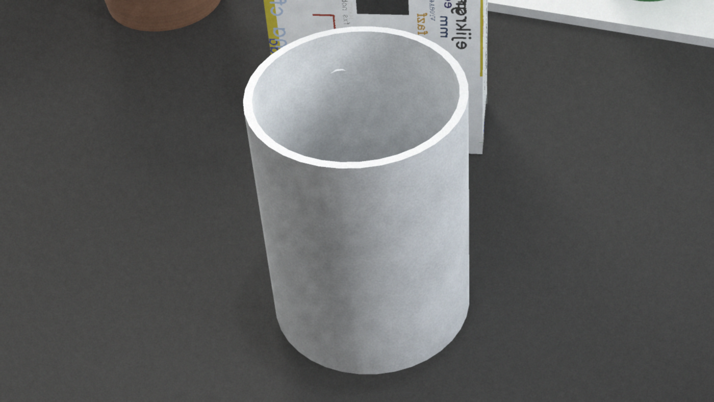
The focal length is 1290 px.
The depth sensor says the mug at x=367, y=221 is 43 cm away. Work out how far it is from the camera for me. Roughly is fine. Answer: 43 cm
